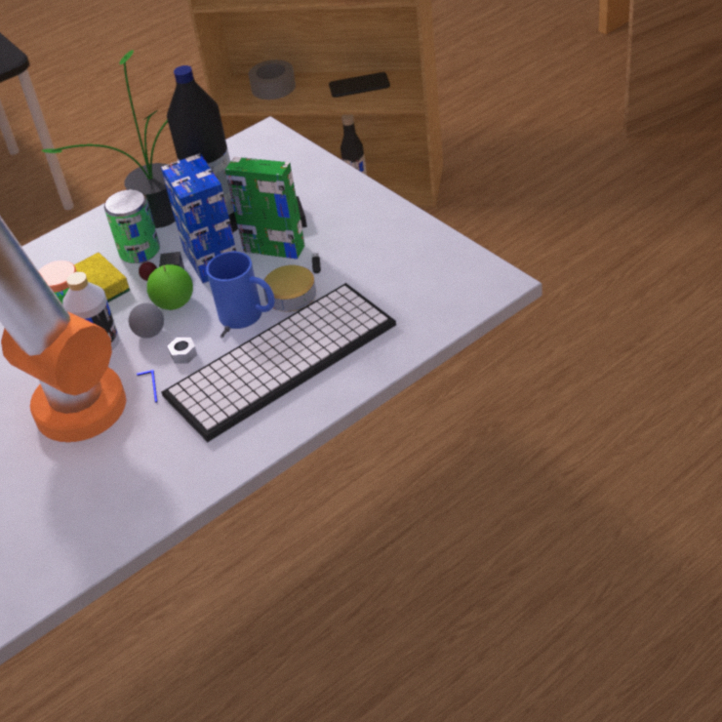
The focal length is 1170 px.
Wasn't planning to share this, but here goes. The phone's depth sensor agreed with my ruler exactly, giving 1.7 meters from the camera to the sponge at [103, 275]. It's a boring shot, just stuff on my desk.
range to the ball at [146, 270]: 1.7 meters
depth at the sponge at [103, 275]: 1.7 meters
